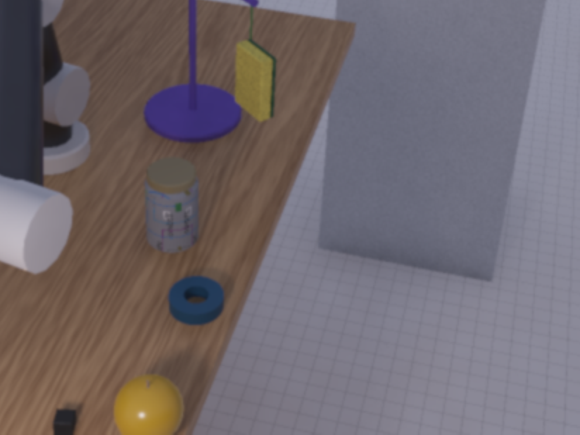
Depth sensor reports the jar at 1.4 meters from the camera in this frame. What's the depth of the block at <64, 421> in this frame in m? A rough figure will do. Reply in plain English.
1.2 meters.
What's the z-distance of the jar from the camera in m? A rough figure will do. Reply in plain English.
From what you told me, 1.4 meters.
